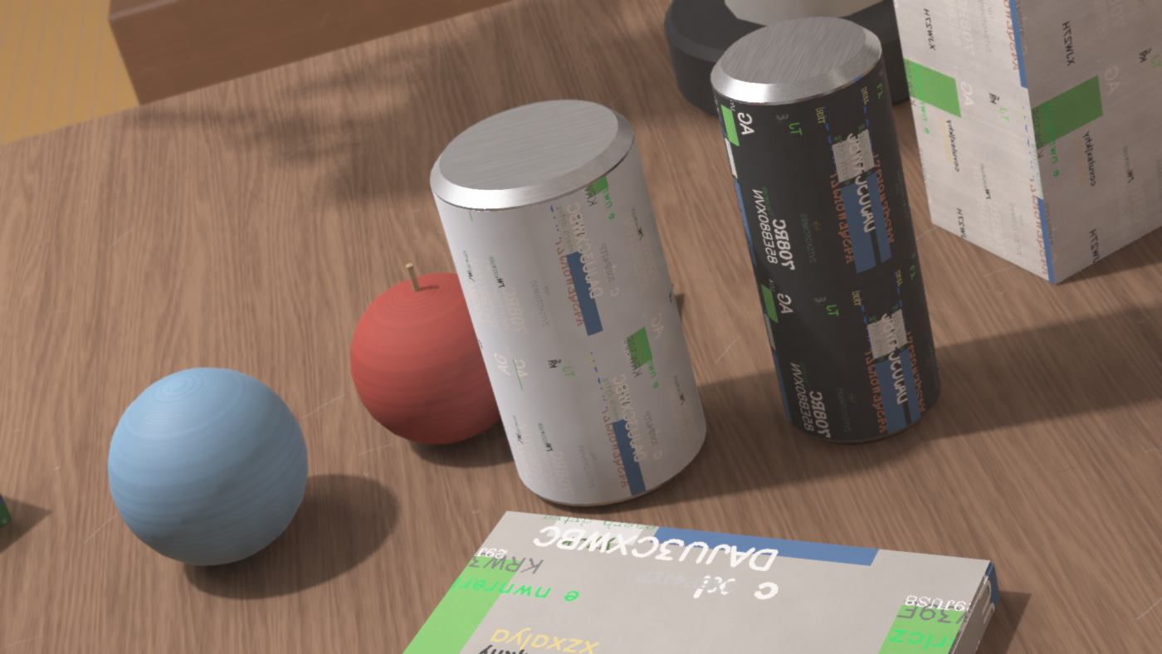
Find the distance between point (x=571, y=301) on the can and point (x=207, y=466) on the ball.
0.132 m
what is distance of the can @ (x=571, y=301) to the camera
0.674 m
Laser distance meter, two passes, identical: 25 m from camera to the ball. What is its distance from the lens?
That 25 m doesn't fit this picture. I'd estimate 0.701 m.
